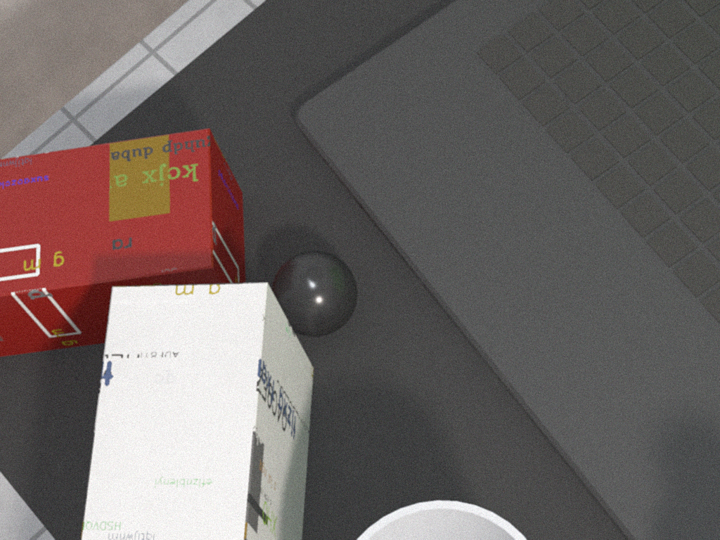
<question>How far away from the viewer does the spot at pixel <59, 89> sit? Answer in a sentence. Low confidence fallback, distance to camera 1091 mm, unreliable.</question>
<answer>Seen from the camera, the spot at pixel <59, 89> lies at a depth of 1215 mm.</answer>
